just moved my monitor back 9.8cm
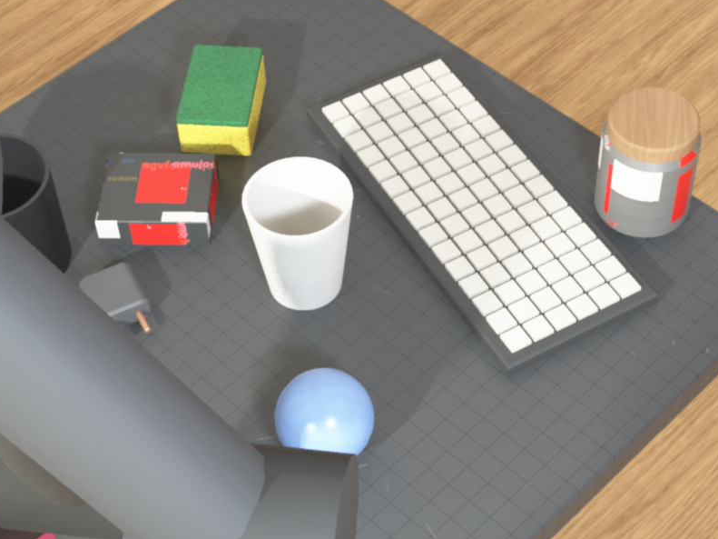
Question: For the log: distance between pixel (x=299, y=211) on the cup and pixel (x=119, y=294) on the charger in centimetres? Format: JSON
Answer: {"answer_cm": 14.5}

